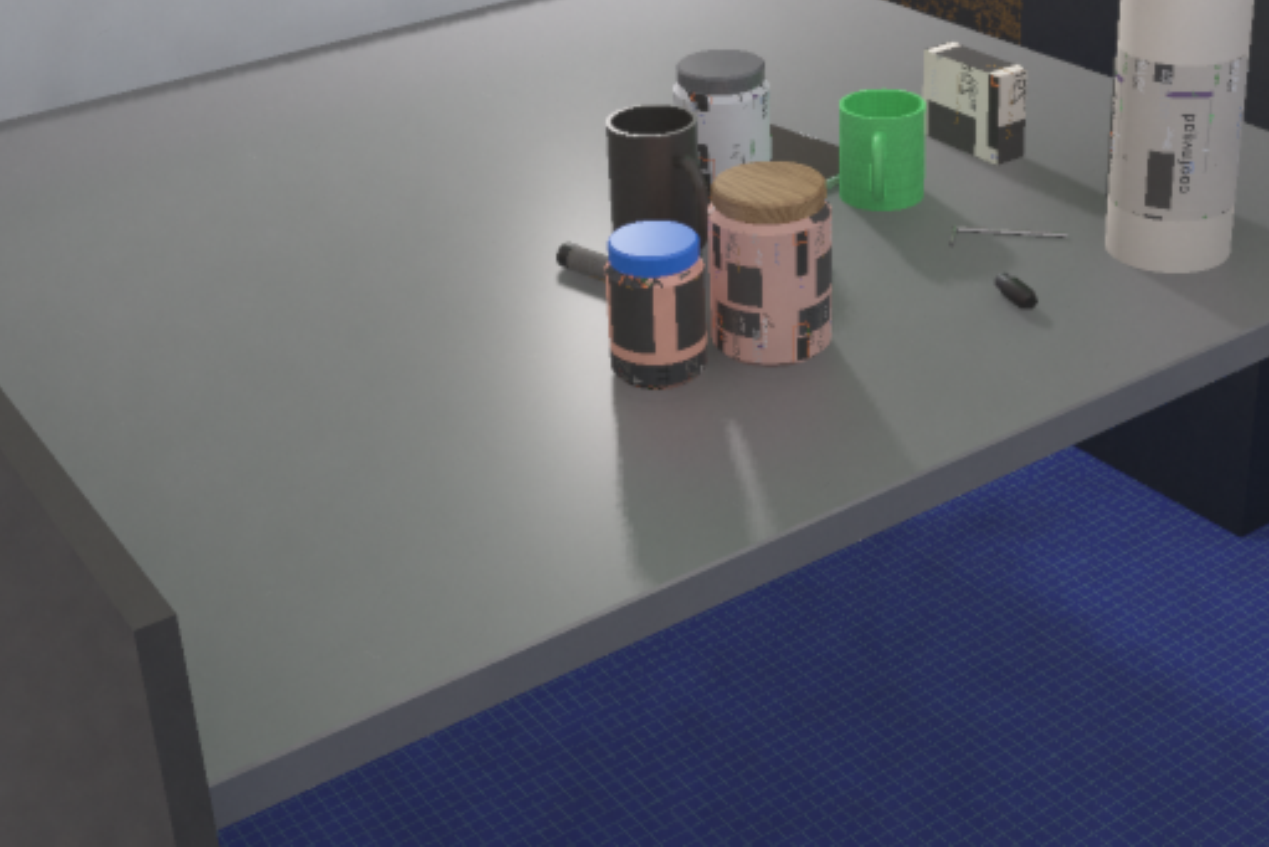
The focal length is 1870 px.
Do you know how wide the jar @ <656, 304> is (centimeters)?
6.1
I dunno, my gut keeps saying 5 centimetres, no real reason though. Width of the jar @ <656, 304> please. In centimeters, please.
6.1
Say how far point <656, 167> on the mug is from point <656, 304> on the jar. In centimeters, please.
17.5
